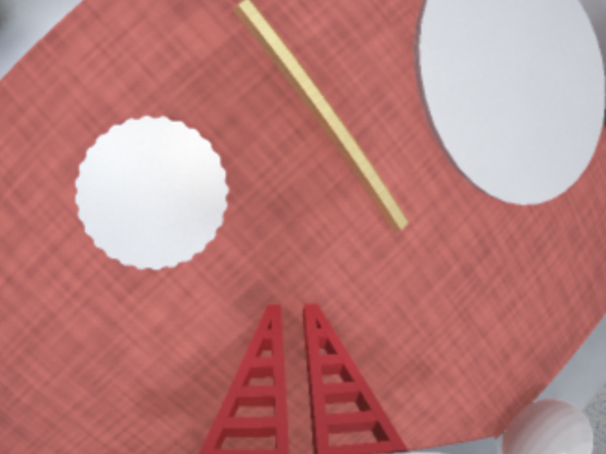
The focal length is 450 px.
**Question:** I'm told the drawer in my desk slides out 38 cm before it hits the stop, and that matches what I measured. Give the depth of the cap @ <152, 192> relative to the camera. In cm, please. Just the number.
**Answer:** 10.3

